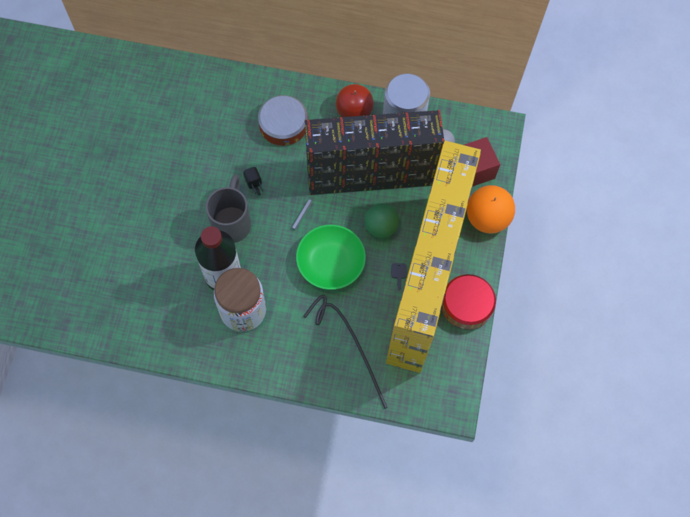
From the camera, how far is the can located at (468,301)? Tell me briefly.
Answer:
Roughly 1.51 metres.
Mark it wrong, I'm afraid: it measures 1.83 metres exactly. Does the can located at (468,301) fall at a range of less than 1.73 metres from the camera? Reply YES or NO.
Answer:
NO
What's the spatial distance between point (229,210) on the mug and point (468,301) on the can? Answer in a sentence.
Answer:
I get 0.52 metres.
